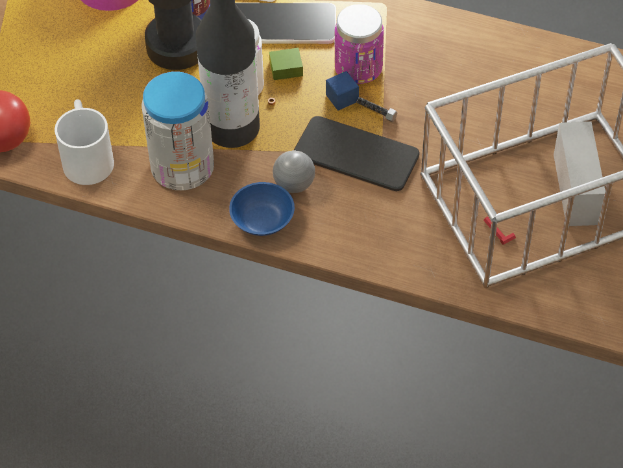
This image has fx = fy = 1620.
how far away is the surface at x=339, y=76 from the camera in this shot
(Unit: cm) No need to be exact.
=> 225 cm
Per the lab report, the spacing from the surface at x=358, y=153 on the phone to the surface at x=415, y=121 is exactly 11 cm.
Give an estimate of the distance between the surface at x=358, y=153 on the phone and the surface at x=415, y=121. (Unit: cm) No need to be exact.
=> 11 cm
